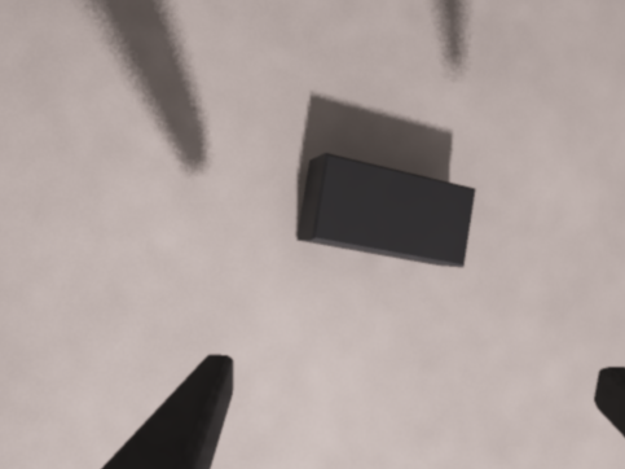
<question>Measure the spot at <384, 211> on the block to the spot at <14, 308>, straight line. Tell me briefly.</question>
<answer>They're about 113 mm apart.</answer>
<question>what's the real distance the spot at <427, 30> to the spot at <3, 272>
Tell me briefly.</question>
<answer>160 mm</answer>
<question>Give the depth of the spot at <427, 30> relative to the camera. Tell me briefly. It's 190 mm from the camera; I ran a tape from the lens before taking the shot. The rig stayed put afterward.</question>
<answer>That's 190 mm.</answer>
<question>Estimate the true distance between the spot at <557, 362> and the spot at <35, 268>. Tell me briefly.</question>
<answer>It comes to 191 mm.</answer>
